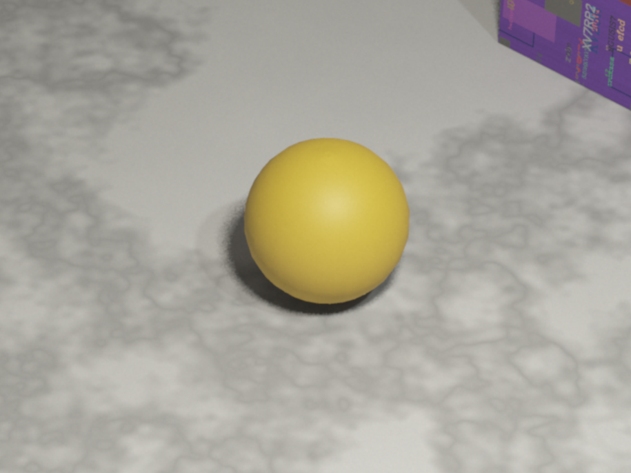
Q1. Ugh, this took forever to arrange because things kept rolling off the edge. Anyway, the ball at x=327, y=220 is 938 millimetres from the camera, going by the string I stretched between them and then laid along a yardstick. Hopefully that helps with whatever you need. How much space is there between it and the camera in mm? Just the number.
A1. 938

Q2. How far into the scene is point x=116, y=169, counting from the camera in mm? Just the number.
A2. 1039

